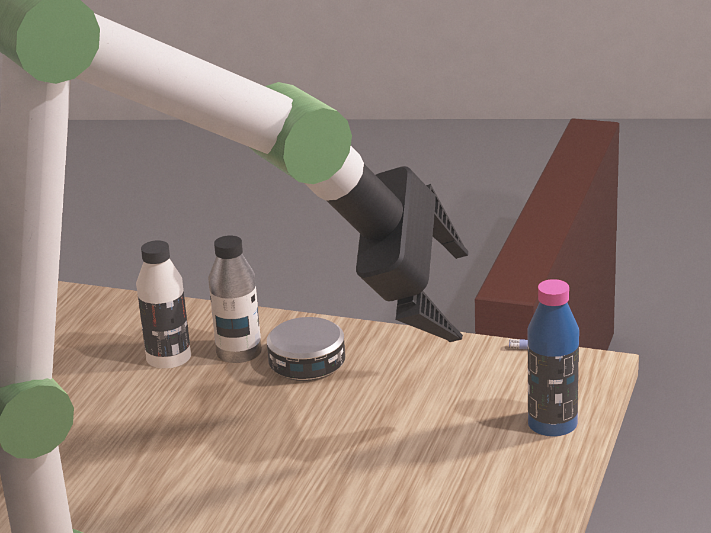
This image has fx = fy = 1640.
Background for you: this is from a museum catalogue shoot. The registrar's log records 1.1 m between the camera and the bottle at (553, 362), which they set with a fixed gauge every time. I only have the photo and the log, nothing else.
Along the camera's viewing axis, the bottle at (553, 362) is 1.1 m out.
